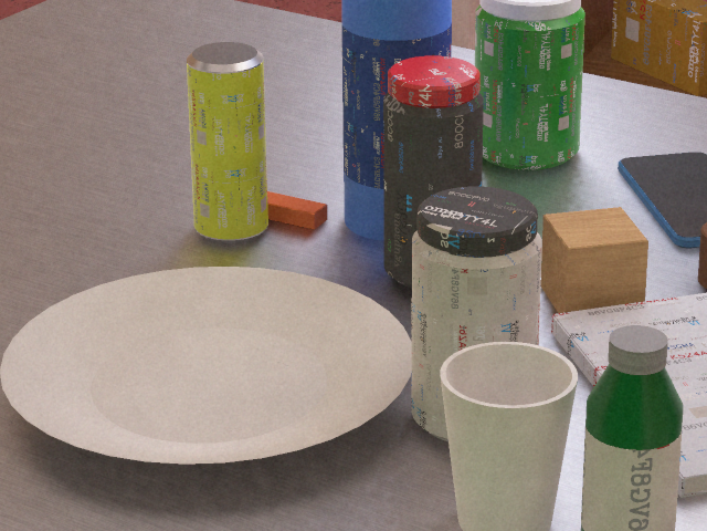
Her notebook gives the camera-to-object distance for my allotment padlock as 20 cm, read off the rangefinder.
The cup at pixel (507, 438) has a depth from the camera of 109.1 cm.
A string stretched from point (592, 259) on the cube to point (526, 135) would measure 24.6 cm.
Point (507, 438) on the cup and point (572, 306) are 28.2 cm apart.
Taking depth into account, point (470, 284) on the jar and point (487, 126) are 43 cm apart.
